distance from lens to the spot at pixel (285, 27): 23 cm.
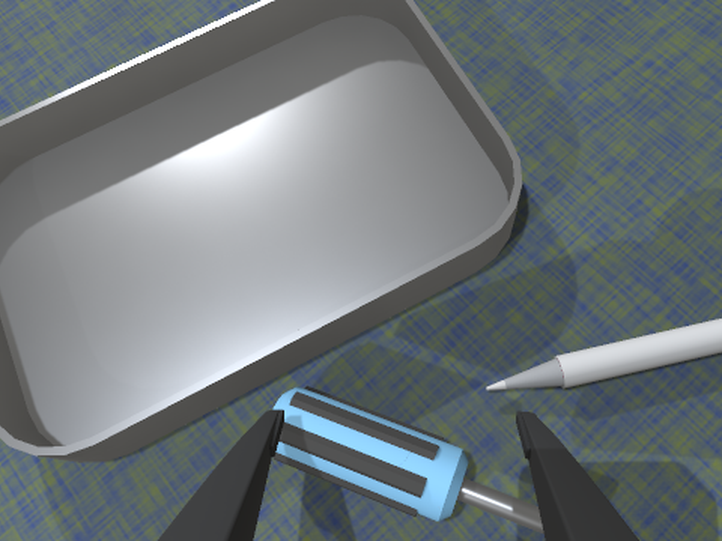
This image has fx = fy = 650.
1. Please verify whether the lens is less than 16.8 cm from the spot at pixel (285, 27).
No
